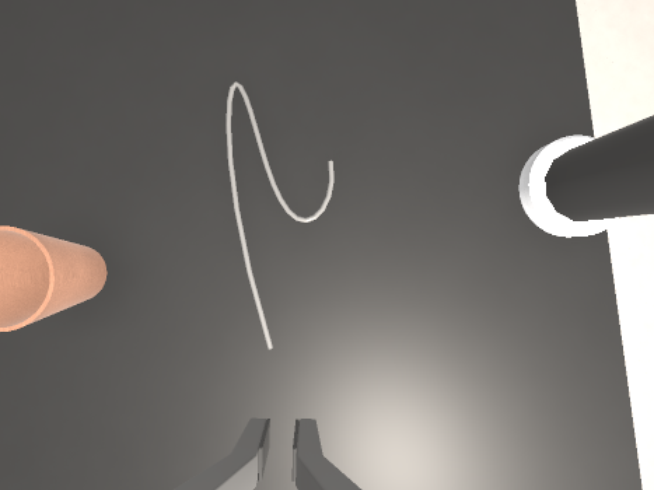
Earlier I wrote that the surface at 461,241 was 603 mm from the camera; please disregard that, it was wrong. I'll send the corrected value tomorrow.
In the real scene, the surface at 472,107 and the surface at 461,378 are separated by 251 mm, point to point.
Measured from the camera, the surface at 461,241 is 369 mm away.
